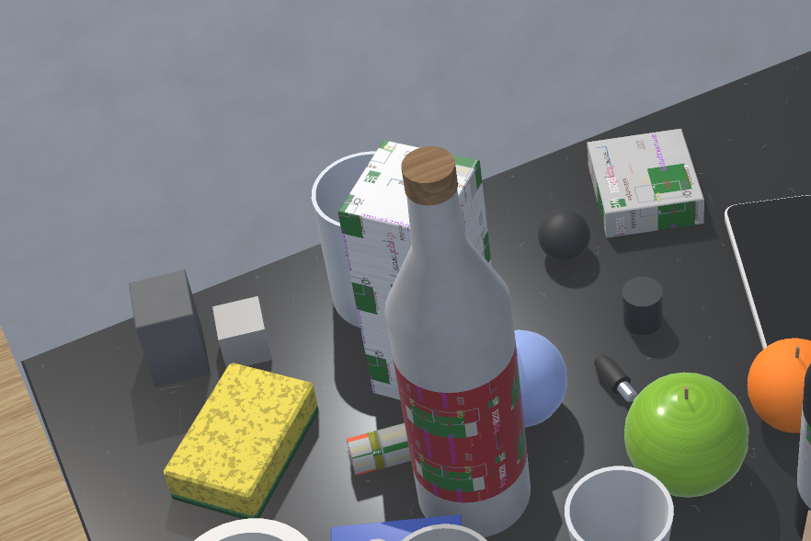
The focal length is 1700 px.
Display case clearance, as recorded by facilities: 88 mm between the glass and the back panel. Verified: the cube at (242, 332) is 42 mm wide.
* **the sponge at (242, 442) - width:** 87 mm
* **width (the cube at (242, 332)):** 42 mm
